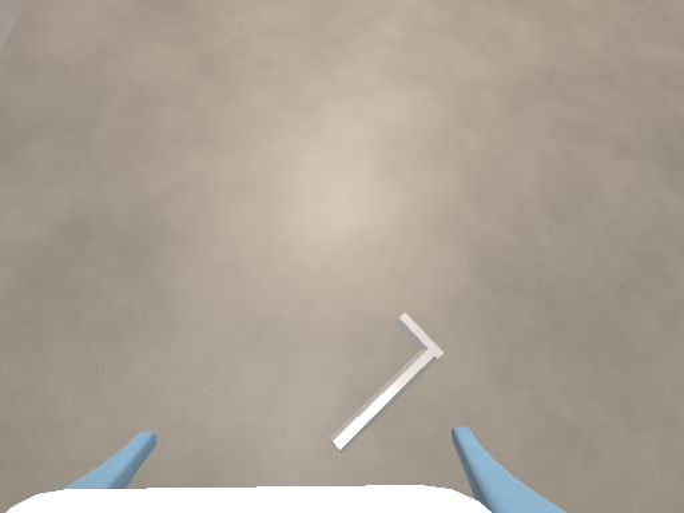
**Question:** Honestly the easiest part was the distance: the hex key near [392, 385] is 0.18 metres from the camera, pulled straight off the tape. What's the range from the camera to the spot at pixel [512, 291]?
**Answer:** Depth: 0.21 metres.

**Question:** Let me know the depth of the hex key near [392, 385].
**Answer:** 0.18 metres from the camera.

